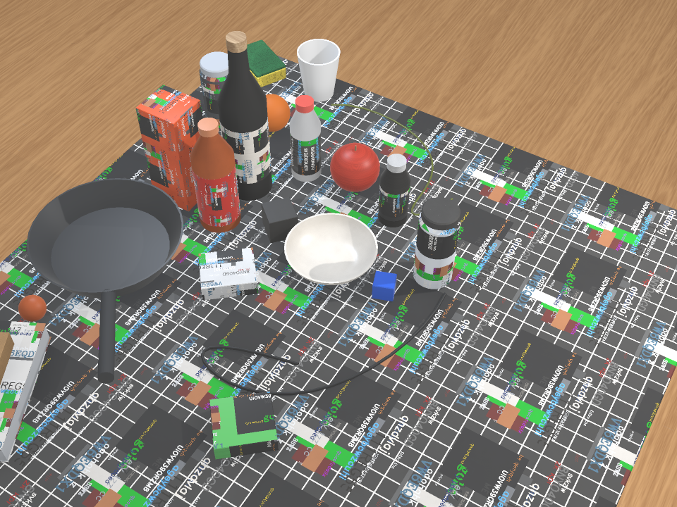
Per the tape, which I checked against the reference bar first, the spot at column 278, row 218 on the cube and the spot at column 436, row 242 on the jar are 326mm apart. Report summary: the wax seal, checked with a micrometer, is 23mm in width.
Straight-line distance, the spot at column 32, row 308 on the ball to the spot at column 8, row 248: 1616mm.
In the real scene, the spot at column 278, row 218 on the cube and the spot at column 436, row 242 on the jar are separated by 326mm, point to point.
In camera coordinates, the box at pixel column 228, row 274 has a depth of 1651mm.
